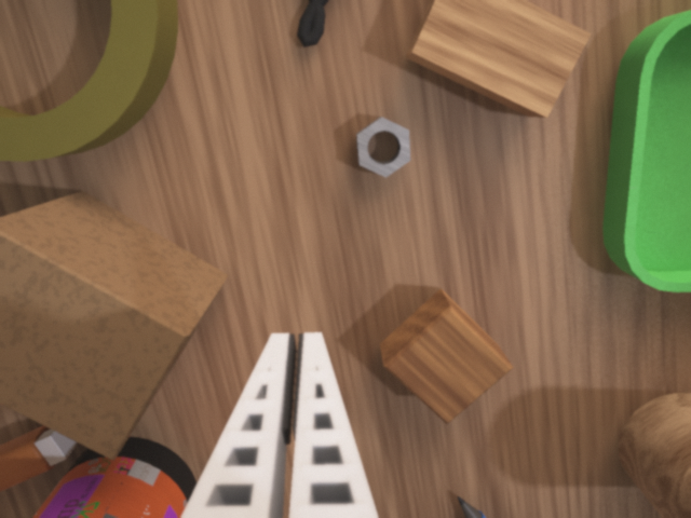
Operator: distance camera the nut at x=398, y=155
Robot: In camera coordinates, the nut at x=398, y=155 has a depth of 205 mm.
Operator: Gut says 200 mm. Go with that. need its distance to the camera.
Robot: The camera depth at the nut at x=398, y=155 is 205 mm.
